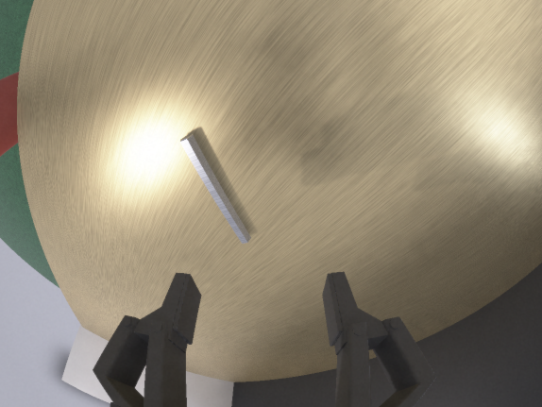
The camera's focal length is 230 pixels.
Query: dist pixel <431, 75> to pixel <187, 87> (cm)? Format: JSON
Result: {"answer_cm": 12.9}
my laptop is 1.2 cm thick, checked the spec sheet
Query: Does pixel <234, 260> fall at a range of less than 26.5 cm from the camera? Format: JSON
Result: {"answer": true}
